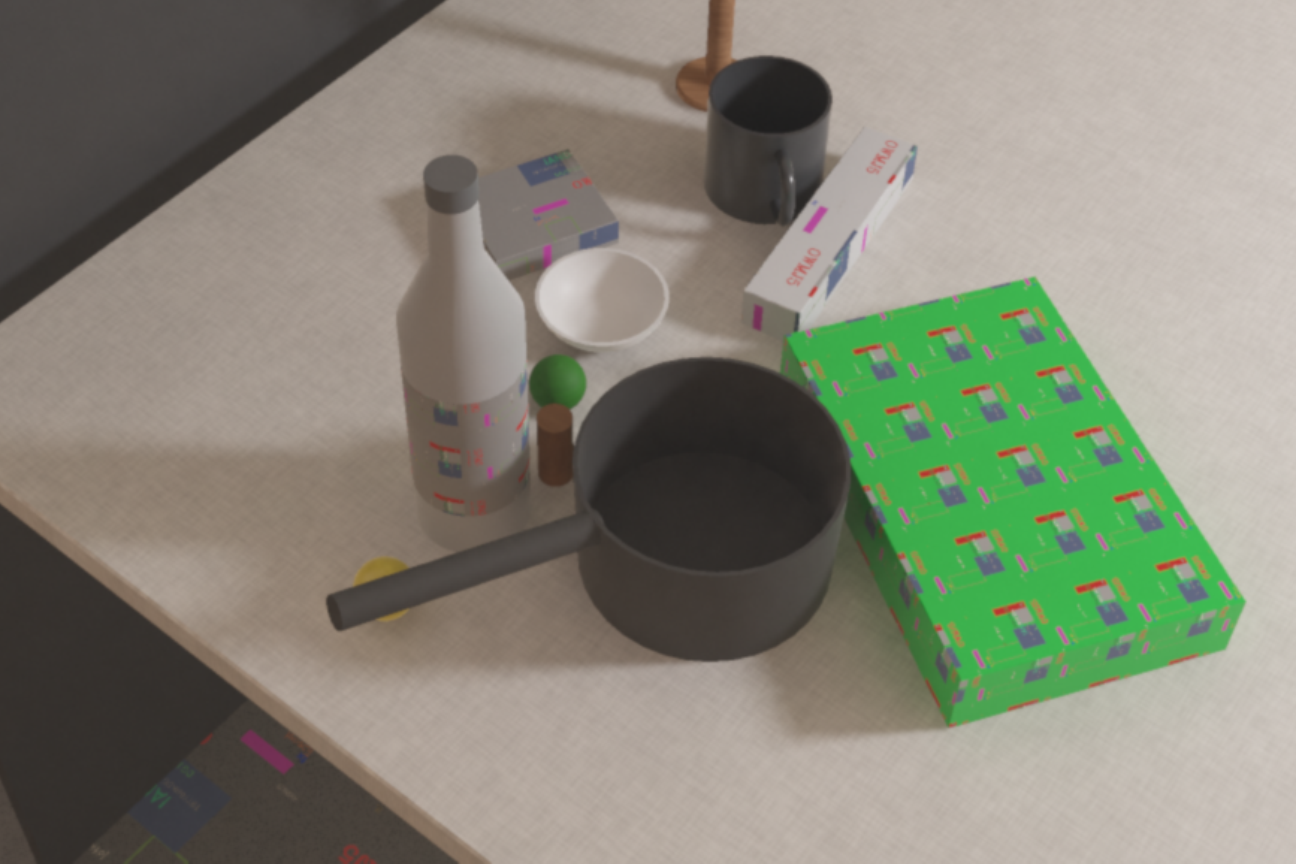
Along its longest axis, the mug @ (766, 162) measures 0.13 m.
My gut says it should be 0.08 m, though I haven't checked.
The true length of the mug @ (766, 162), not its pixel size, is 0.13 m.
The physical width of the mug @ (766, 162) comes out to 0.09 m.
